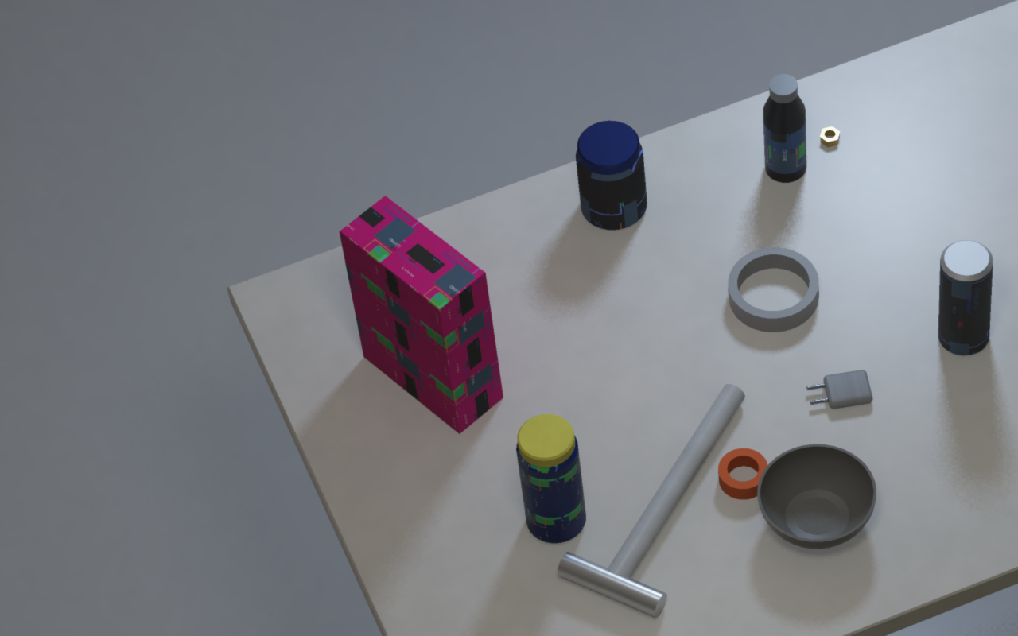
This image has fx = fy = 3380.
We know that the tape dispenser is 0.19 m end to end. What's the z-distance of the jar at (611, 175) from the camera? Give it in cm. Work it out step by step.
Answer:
Physical size ≈ 12.1 cm
Edge pixels: (606, 120), (615, 229)
Size in the image = sqrt((615 - 606)^2 + (229 - 120)^2) = 109 px
Depth = focal length * physical size / size in the image = 3380 * 12.1 / 109 = 375.2 cm
